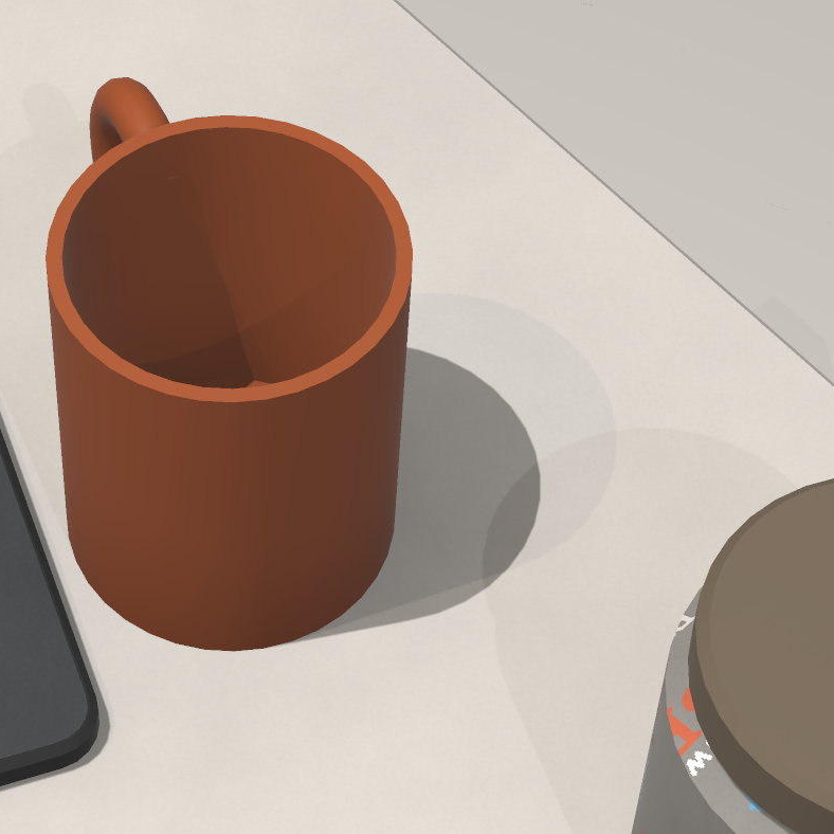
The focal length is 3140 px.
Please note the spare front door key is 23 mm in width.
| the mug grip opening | 65 mm |
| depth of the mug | 638 mm |
